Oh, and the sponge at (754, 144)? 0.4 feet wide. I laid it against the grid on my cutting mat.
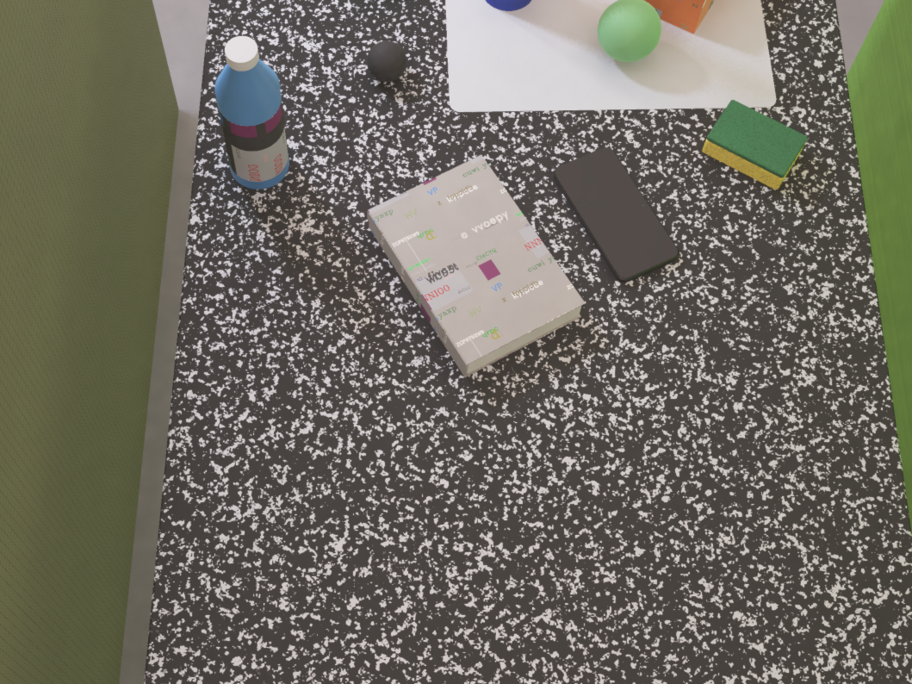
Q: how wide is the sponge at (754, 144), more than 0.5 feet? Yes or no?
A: no
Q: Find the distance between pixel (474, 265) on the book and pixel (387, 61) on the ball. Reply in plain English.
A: It comes to 1.2 feet.
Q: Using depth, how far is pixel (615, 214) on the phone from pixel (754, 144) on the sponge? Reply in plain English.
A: It comes to 0.7 feet.
